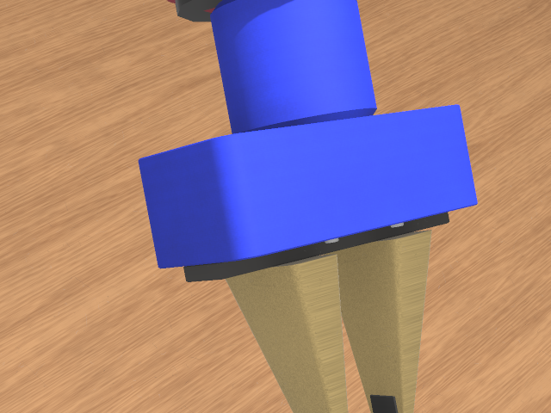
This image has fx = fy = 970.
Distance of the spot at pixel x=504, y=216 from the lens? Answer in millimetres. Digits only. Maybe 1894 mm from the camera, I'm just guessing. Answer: 1805
